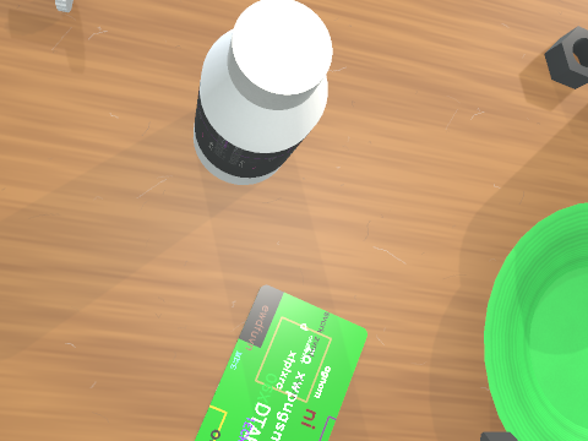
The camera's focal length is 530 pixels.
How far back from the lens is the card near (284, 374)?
approx. 0.232m
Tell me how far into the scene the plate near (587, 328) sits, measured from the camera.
approx. 0.266m
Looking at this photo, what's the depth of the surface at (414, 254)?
approx. 0.255m
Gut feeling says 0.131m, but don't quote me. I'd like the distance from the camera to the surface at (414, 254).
approx. 0.255m
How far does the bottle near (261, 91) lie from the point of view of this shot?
approx. 0.154m
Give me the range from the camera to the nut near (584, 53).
approx. 0.288m
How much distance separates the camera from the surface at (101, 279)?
approx. 0.221m
